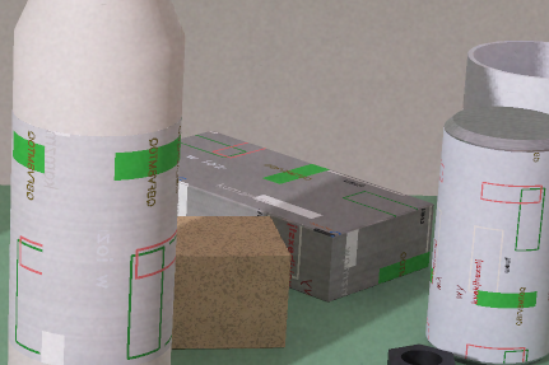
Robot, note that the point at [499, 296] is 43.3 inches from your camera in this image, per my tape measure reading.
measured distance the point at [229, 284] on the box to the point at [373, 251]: 5 inches.
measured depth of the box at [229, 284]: 43.6 inches.
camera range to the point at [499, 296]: 43.3 inches.
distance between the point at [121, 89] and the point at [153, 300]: 4.1 inches.
